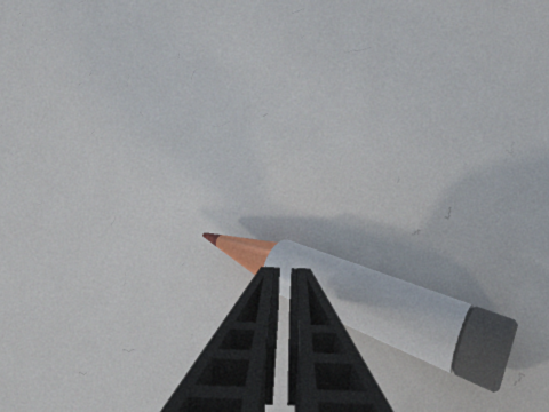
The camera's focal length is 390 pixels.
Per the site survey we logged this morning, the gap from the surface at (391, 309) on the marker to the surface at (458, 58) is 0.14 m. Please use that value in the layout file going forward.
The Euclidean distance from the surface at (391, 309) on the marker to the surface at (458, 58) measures 0.14 m.
